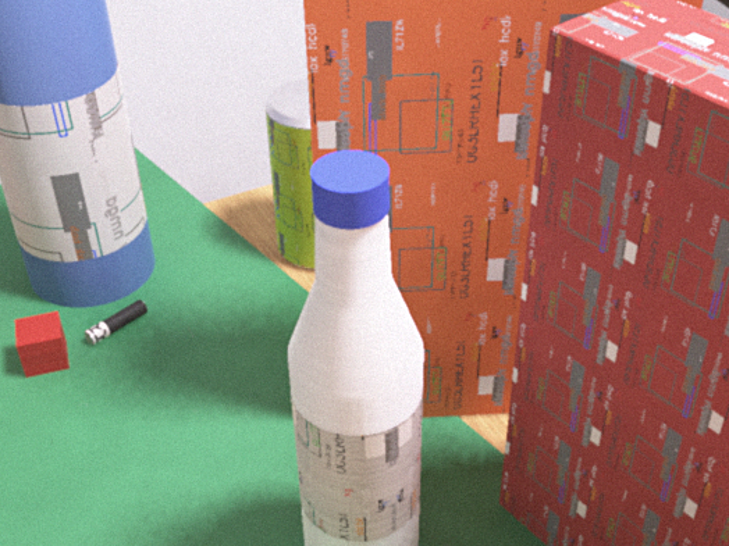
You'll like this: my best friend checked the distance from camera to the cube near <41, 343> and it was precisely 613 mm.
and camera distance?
613 mm.
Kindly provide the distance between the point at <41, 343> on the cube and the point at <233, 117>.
Approx. 561 mm.
